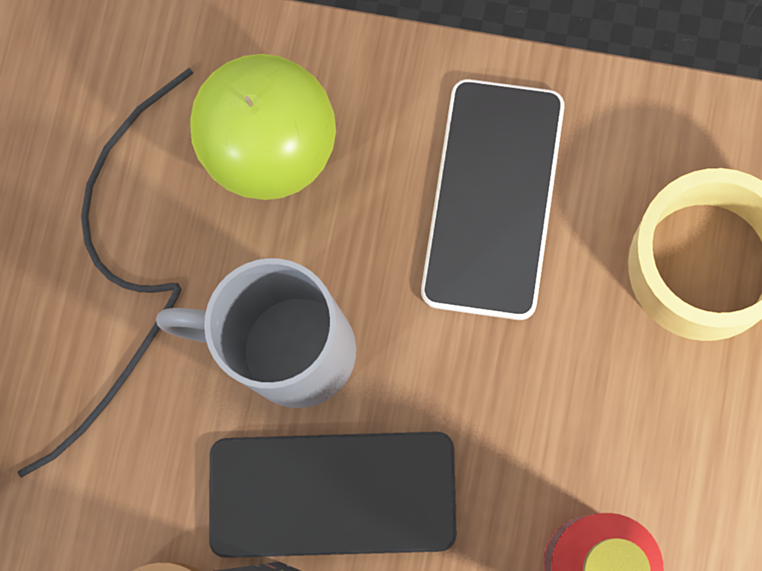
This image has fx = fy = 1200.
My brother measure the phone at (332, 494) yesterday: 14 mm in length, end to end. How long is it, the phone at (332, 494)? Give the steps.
14 mm can't be right, so I'll go by the picture.
Distance: about 70.1 cm
Edge pixels: (209, 498), (455, 491)
Span in the image = sqrt((455 - 209)^2 + (498 - 491)^2) = 246 px
Actual span = distance * span in the image / focal length = 70.1 * 246 / 1200 = 14.4 cm
